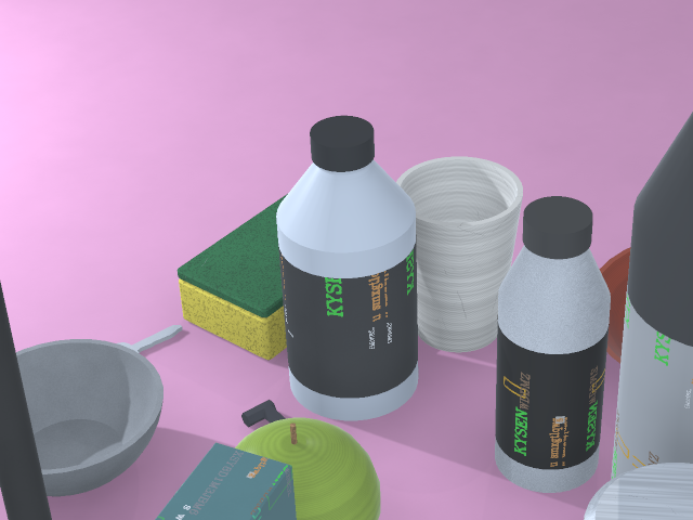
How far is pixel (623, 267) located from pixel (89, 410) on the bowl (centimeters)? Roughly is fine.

30 cm

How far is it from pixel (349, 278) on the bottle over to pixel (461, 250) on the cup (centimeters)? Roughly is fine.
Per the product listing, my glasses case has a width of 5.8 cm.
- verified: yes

7 cm

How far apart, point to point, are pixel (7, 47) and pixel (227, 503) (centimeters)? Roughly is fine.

63 cm

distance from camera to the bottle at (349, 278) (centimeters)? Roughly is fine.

70 cm

